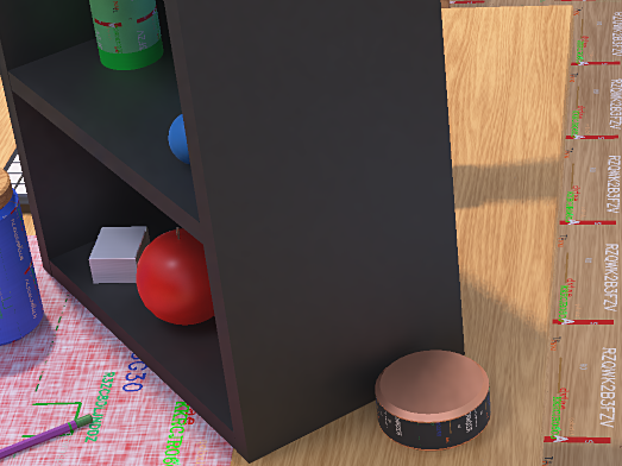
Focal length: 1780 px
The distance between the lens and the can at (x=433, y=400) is 1.3 metres.
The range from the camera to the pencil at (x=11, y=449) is 1.35 metres.
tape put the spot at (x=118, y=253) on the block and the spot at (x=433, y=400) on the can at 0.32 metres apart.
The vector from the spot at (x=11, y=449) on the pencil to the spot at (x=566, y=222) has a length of 1.57 metres.
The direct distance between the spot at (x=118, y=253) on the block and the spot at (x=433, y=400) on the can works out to 0.32 metres.
